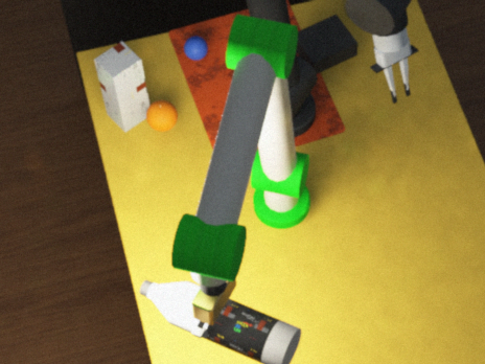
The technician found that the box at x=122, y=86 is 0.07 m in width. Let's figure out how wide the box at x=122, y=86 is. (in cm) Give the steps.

Actual span ≈ 7.0 cm (your figure)
Answer: 7.0 cm
